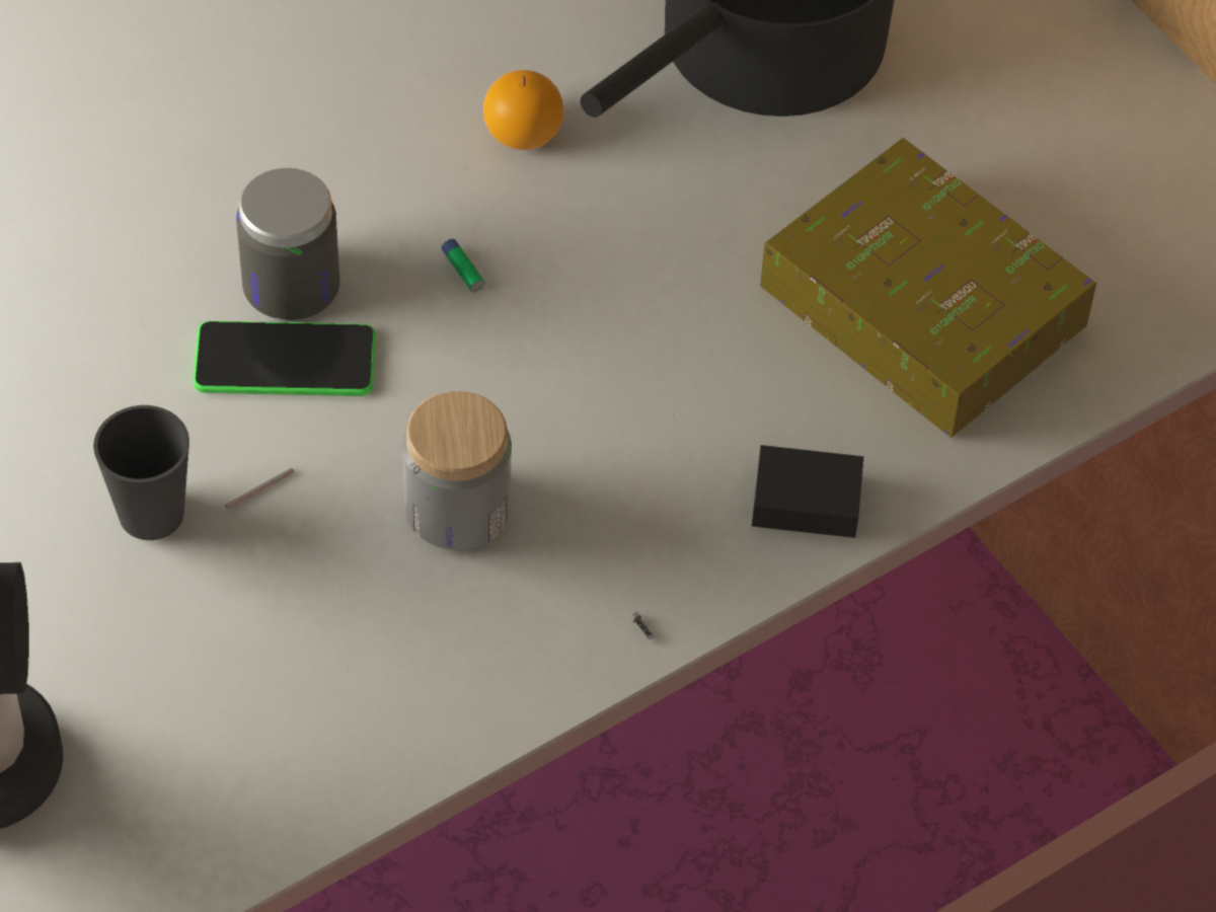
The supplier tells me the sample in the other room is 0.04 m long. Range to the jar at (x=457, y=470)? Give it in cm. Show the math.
True size ~ 12.5 cm
Endpoints: (457, 391), (457, 549)
Size in pixels = 549 - 391 = 158 px
Focal length ~ 3380 px
Depth = focal length * true size / size in pixels = 3380 * 12.5 / 158 = 267.4 cm
